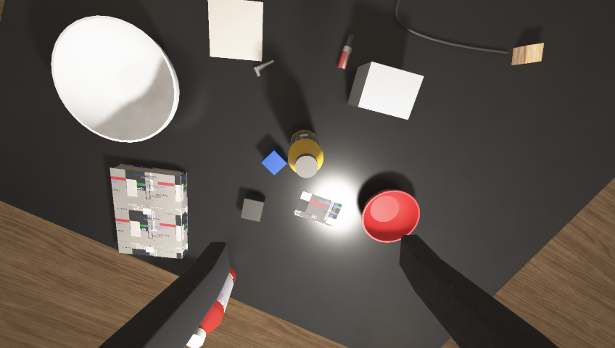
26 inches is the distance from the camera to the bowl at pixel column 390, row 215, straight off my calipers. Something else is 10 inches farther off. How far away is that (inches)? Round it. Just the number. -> 36
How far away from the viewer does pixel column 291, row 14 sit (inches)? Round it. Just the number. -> 20
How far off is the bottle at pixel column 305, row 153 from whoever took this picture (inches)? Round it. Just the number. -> 17
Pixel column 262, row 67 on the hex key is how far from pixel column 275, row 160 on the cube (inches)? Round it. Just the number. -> 8
